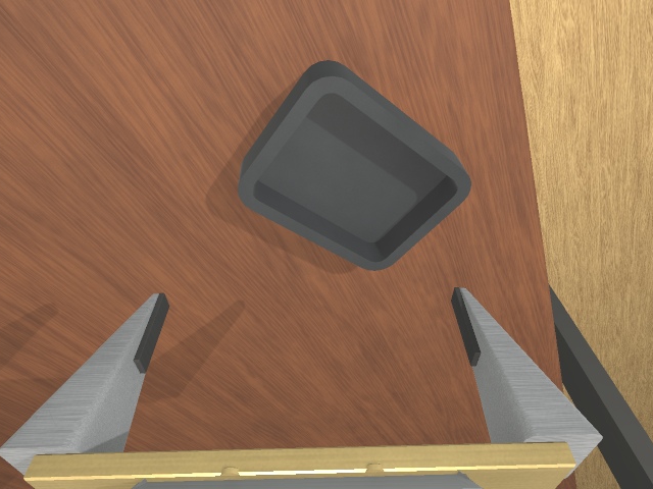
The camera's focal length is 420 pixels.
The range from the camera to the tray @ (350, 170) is 226 mm.
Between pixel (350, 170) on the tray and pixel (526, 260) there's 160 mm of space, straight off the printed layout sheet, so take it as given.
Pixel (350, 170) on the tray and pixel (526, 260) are 160 mm apart.
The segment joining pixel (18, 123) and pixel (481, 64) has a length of 238 mm.
